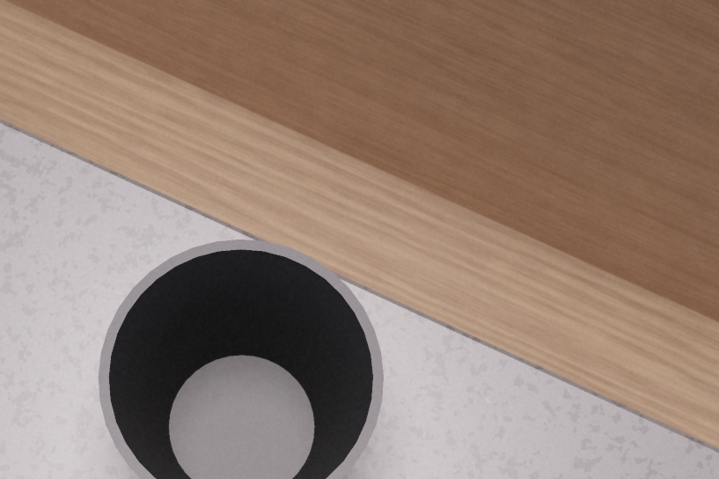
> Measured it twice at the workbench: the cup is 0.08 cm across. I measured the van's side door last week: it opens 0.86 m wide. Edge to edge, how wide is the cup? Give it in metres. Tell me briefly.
I think there's been a mix-up: it looks like 0.08 m, not 0.08 cm.
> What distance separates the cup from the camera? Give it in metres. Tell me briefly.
I'd estimate 0.48 m.
